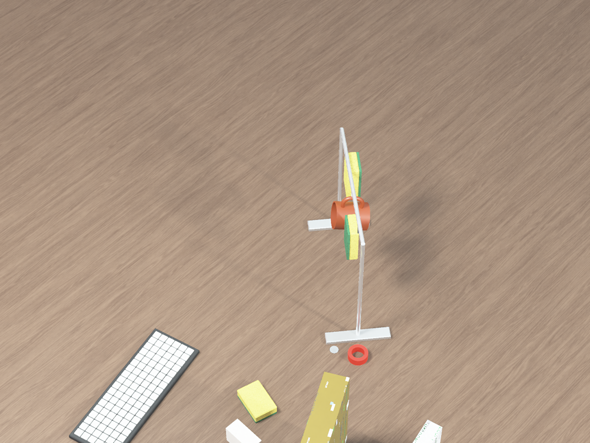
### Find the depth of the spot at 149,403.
Roughly 345 cm.

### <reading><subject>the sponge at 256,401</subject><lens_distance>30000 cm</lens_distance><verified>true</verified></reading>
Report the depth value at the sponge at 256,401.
It looks closer to 344 cm, so I'd double-check that 30000 cm.

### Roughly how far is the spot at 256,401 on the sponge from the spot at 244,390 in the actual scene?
Roughly 4 cm.

